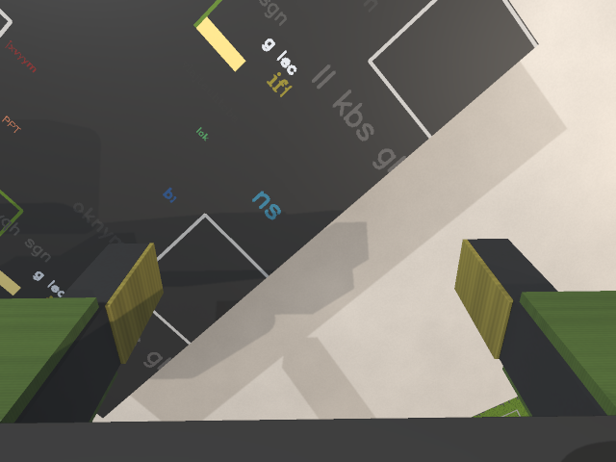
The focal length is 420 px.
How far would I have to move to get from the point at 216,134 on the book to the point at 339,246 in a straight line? 7.7cm
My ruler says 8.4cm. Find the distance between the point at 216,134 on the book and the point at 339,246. 8.4cm
